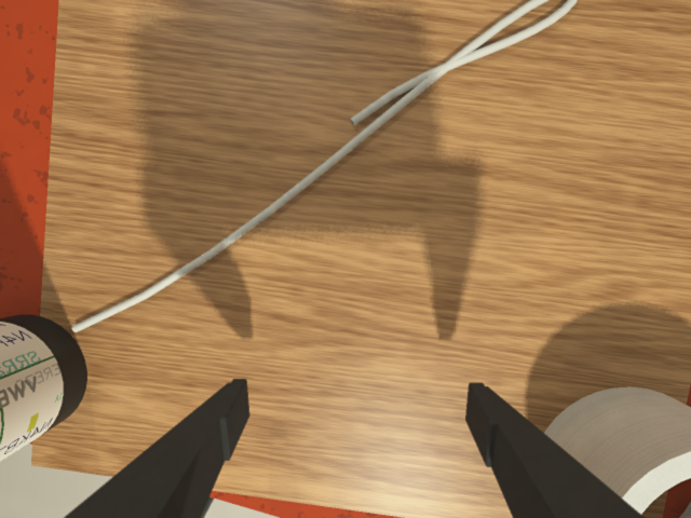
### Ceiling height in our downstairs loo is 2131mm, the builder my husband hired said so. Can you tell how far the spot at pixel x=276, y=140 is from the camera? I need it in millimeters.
The spot at pixel x=276, y=140 sits about 168mm away.

